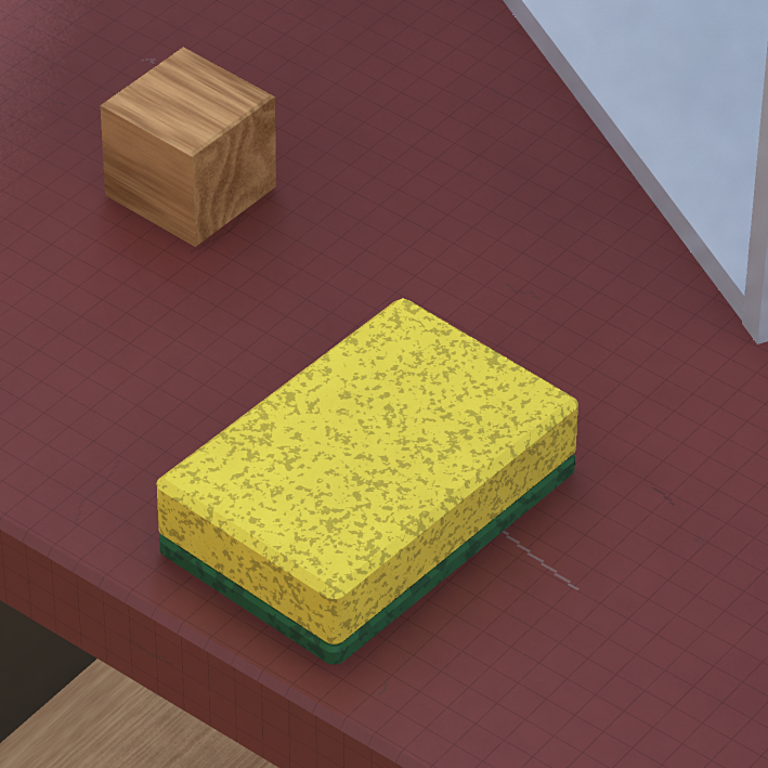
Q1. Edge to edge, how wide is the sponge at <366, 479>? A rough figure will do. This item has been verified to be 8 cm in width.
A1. 8 cm

